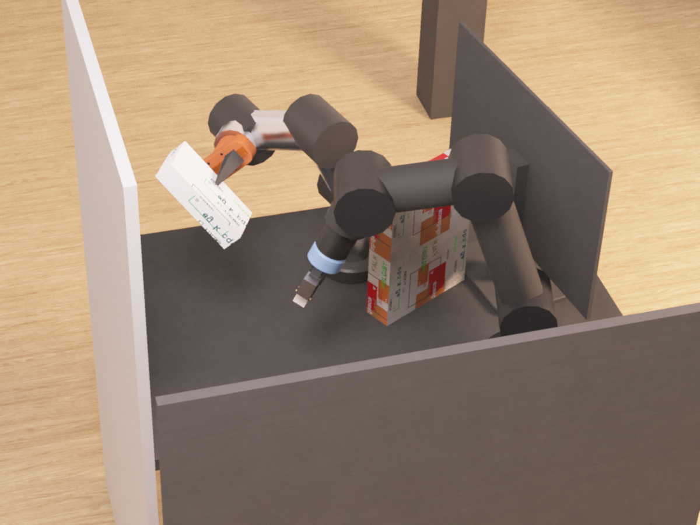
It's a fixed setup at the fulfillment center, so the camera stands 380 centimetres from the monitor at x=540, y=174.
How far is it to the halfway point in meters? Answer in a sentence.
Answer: Going by the figure you gave, it's 1.9 m.
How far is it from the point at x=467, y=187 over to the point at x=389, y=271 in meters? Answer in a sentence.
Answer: From the point at x=467, y=187 to the point at x=389, y=271 it is 0.46 m.
